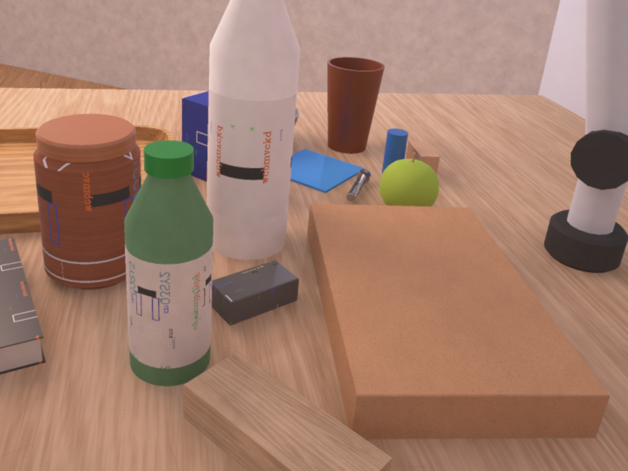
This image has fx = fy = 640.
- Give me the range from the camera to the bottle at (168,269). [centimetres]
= 38.8
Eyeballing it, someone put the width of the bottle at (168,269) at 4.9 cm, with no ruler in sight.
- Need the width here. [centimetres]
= 5.4
